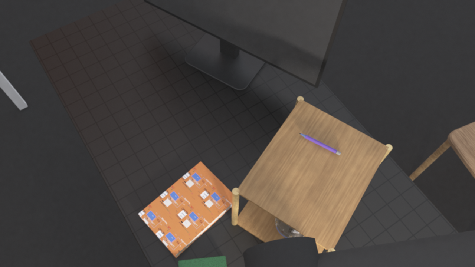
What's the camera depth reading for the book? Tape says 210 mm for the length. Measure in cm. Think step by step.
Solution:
Actual size = 21.0 cm (from the question)
Edge pixels: (157, 235), (220, 180)
Size in pixels = √((220 − 157)² + (235 − 180)²) = 84 px
Focal length ≈ 420 px
Depth = focal length × actual size / size in pixels = 420 × 21.0 / 84 = 105.0 cm
